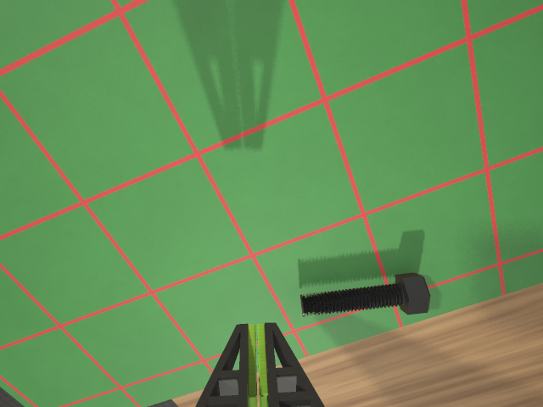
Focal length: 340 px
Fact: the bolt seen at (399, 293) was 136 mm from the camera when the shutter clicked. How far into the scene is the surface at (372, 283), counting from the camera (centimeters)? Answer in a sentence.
The z-distance from the camera to the surface at (372, 283) is 14.6 cm.

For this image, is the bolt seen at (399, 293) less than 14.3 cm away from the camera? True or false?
true

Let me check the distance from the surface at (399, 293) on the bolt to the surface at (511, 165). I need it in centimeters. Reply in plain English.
Straight-line distance, the surface at (399, 293) on the bolt to the surface at (511, 165): 6.2 cm.

